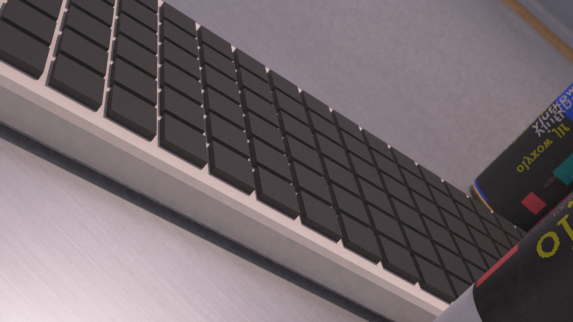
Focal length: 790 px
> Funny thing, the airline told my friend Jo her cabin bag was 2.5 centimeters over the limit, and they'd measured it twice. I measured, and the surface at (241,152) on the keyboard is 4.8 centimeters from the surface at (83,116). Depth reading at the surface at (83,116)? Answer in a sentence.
That's 17.3 centimeters.
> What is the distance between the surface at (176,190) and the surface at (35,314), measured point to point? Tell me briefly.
Straight line: 5.5 centimeters.
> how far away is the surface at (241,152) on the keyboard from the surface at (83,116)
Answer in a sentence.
It's 4.8 centimeters.
